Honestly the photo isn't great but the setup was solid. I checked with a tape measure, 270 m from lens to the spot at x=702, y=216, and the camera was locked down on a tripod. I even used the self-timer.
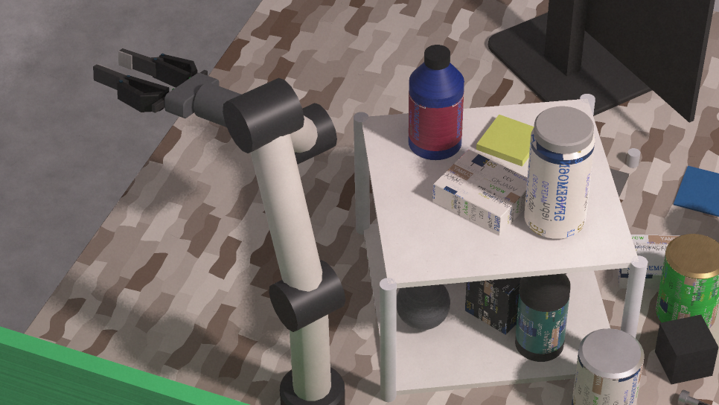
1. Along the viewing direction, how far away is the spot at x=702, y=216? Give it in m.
It looks closer to 2.13 m, so I'd double-check that 270 m.
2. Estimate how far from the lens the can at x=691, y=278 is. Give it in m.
1.91 m.
